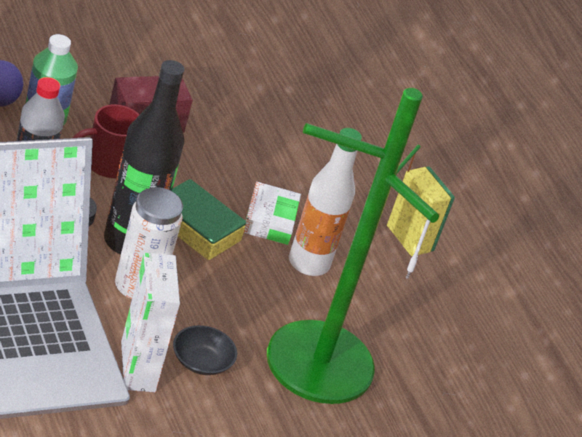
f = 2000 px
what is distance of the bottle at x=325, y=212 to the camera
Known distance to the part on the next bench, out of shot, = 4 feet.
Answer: 8.9 feet.
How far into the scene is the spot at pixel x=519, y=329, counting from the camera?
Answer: 9.2 feet.
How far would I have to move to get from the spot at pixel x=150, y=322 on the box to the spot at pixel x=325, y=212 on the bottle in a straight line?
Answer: 1.2 feet.
